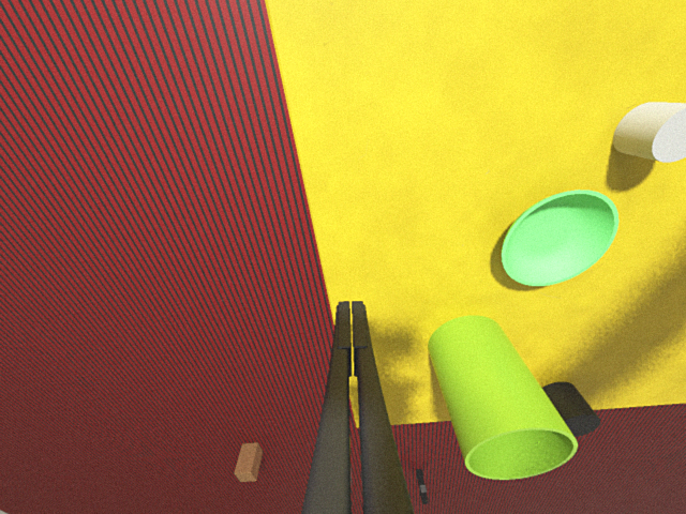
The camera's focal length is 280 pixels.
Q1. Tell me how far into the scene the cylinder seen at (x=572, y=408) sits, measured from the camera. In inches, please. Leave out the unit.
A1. 12.8

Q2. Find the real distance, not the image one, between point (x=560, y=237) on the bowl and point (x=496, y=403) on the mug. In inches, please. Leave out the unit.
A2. 6

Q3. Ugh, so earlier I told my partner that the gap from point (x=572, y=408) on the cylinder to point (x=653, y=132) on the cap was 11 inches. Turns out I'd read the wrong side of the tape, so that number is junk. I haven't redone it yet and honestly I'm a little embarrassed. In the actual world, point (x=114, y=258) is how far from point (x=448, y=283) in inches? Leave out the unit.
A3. 61.5

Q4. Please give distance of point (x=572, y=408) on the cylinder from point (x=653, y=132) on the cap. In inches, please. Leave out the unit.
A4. 12

